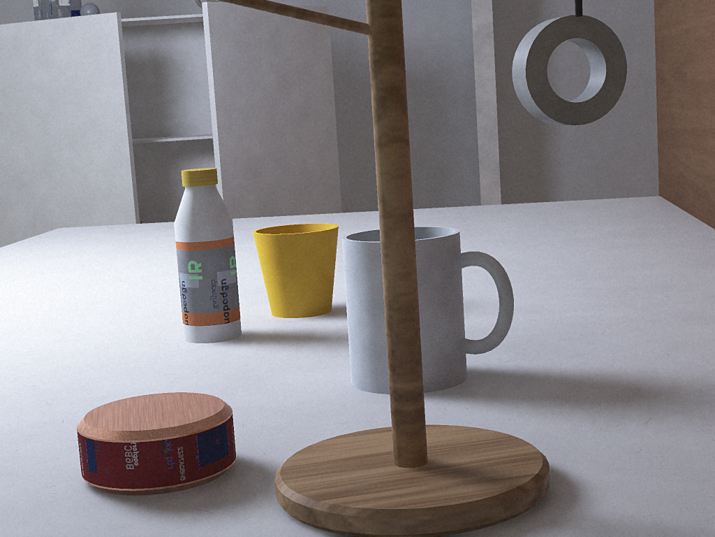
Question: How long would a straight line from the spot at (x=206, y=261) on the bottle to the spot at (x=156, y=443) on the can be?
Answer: They're about 38.7 centimeters apart.

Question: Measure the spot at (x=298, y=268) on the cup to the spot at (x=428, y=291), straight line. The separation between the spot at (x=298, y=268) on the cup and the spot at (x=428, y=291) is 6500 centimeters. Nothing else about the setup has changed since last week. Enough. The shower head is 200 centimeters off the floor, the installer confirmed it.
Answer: That 6500 centimeters doesn't fit this picture. I'd estimate 30.6 centimeters.

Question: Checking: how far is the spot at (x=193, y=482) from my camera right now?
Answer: It's roughly 61.1 centimeters from the lens.

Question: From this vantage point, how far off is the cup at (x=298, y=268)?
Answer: Roughly 105.8 centimeters from the viewpoint.

